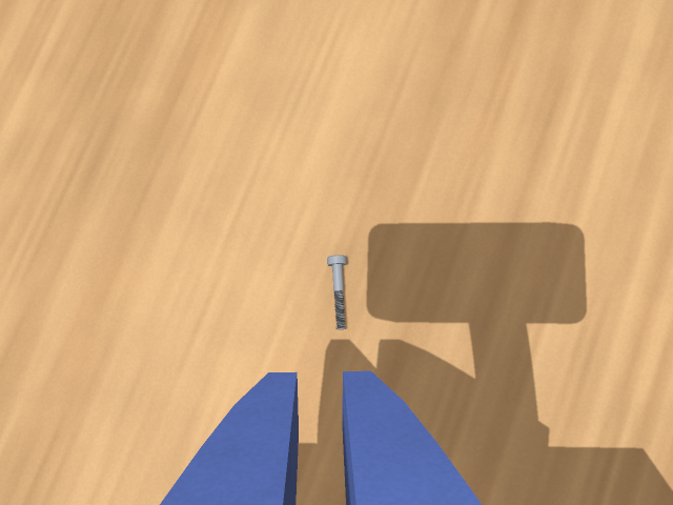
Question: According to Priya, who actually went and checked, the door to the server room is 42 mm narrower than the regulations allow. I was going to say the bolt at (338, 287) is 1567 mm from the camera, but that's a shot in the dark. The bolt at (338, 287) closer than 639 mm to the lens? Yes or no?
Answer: yes

